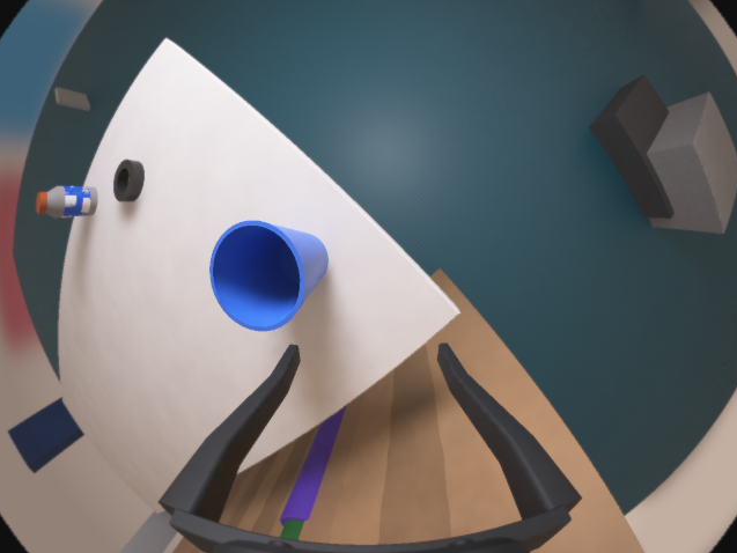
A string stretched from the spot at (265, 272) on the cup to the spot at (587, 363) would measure 148.4 cm.
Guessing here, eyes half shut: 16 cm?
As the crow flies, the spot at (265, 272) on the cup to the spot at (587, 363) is 148.4 cm.
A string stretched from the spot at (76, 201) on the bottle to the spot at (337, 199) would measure 40.4 cm.
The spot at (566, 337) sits 99.9 cm from the camera.
